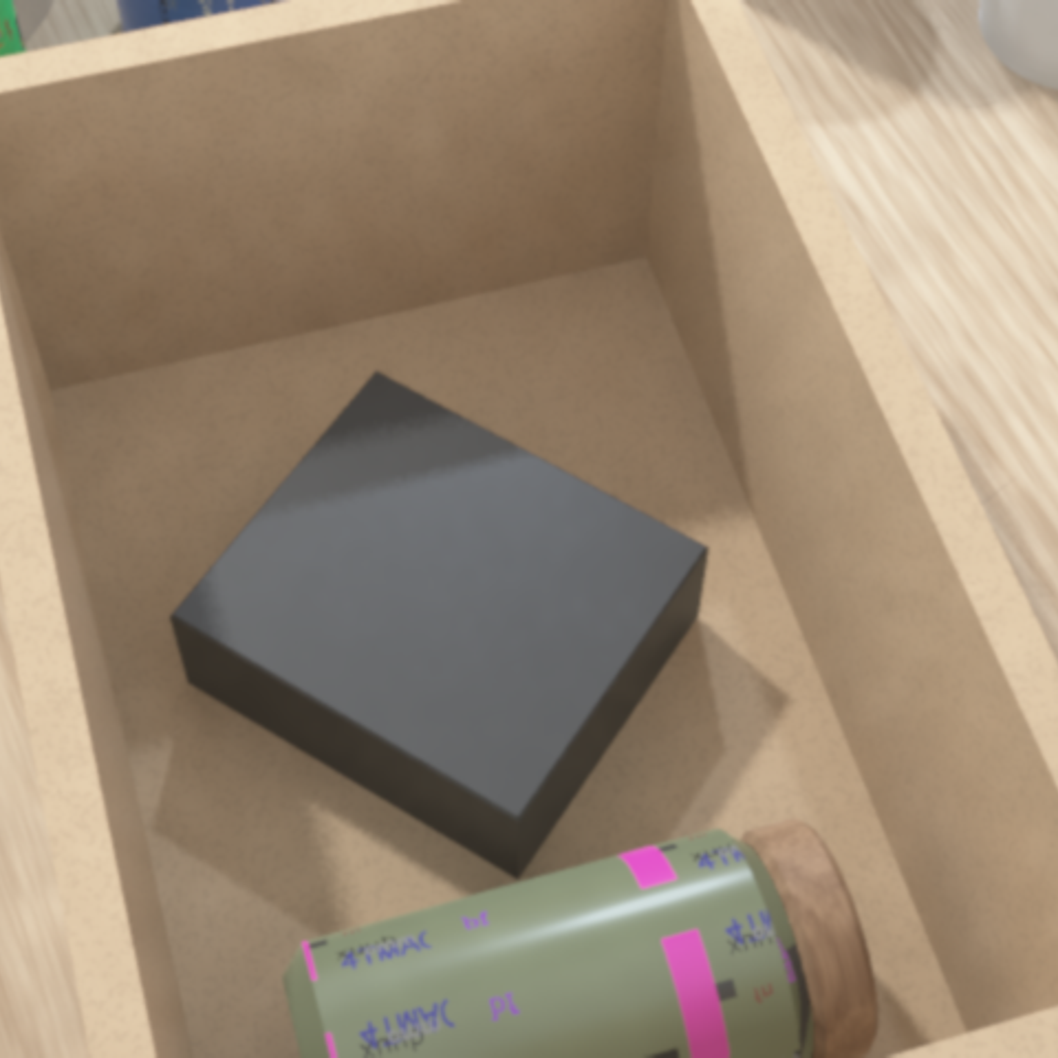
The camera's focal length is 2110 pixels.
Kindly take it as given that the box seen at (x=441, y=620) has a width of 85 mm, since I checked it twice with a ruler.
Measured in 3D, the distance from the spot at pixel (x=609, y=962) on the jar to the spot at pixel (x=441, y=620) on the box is 85 mm.
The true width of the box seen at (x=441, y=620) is 85 mm.
